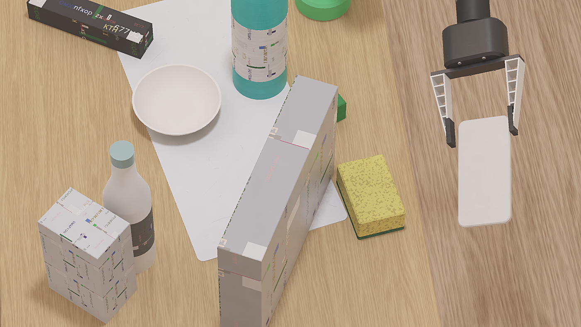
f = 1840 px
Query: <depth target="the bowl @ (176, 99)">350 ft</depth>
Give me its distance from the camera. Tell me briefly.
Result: I think there's been a mix-up: it looks like 8.3 ft, not 350 ft.
